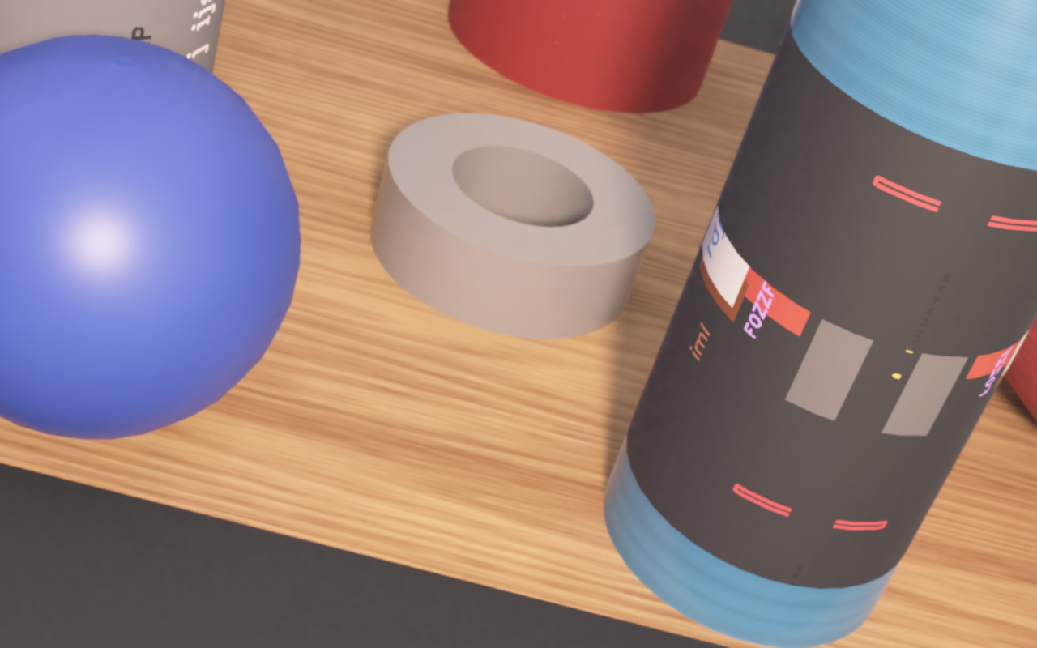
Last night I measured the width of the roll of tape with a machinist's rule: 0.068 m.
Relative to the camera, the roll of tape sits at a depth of 0.381 m.
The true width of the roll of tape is 0.068 m.
